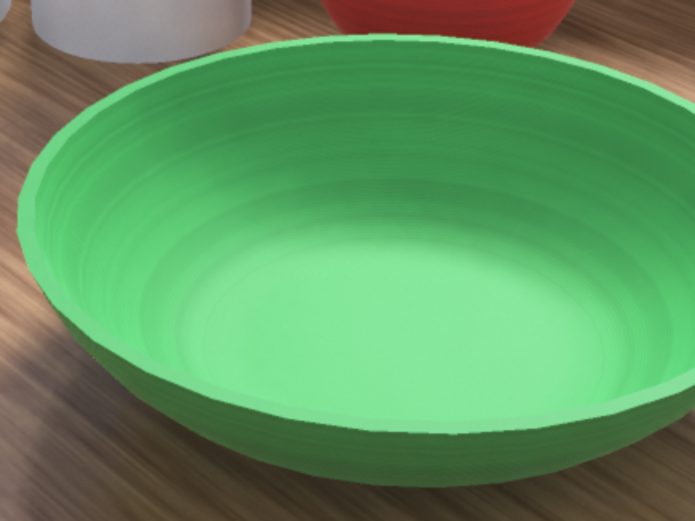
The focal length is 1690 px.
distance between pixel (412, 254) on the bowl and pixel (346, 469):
10 cm.
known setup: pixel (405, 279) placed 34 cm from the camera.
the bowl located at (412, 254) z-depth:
35 cm.
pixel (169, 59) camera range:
43 cm.
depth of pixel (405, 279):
34 cm.
